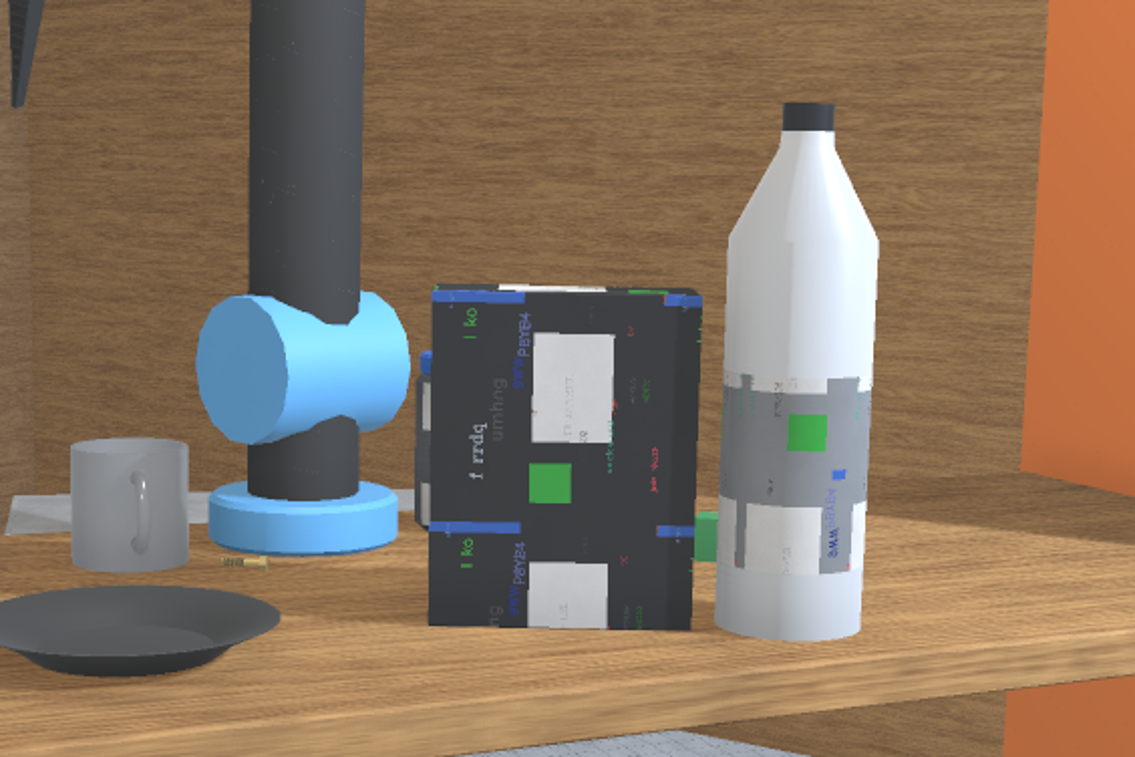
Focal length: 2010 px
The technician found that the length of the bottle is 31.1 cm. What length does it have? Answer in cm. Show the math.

True span = 31.1 cm (from the question)
There's nothing to calculate: the length is 31.1 cm.
